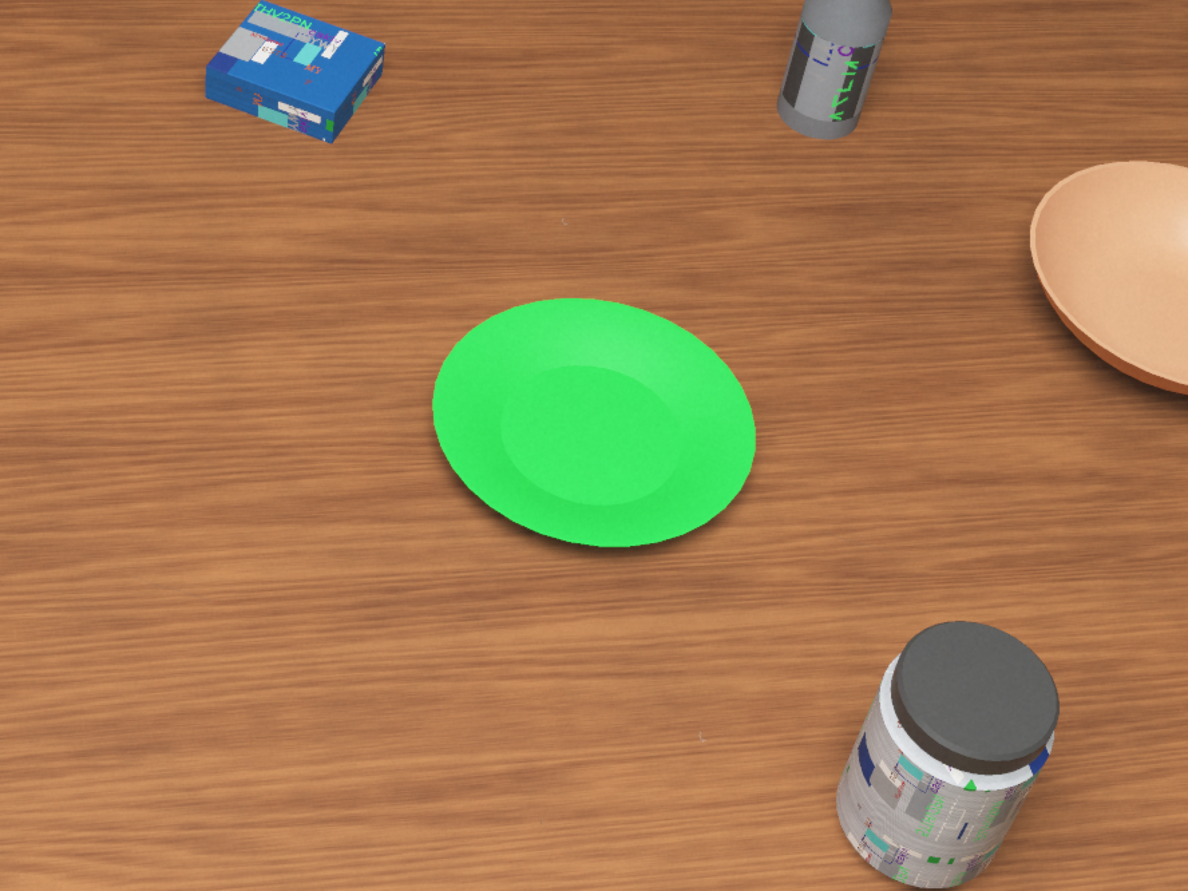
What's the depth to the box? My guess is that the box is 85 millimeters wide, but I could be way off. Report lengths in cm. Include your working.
Physical size ~ 9.0 cm
Opposite edges: (224, 45), (366, 96)
Size in pixels = sqrt((366 - 224)**2 + (96 - 45)**2) = 151 px
Focal length ~ 2180 px
Depth = focal length * physical size / size in pixels = 2180 * 9.0 / 151 = 129.9 cm
